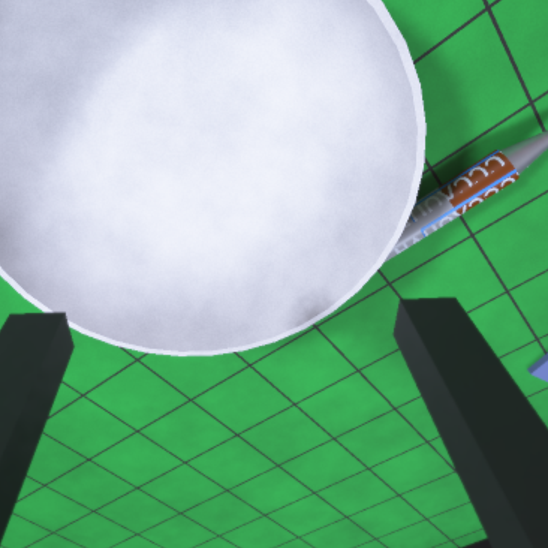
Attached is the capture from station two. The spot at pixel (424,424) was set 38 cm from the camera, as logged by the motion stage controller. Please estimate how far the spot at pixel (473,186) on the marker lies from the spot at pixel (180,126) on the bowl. 14.5 cm
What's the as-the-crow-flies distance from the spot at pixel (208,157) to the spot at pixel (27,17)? 9.6 cm
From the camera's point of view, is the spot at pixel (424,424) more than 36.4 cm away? yep
